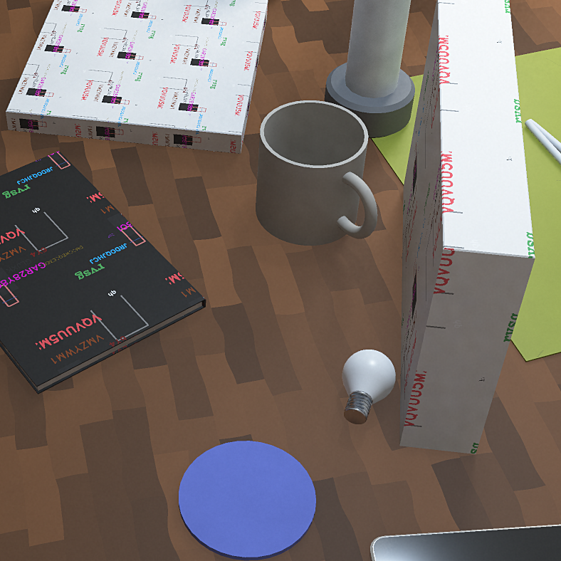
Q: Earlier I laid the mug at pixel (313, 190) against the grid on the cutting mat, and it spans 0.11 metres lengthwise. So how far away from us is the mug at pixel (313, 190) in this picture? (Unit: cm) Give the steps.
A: True size = 11.0 cm (as stated)
Endpoints: (316, 100), (316, 245)
Size in pixels = 245 − 100 = 145 px
Focal length ≈ 1160 px
Depth = focal length × true size / size in pixels = 1160 × 11.0 / 145 = 88.0 cm
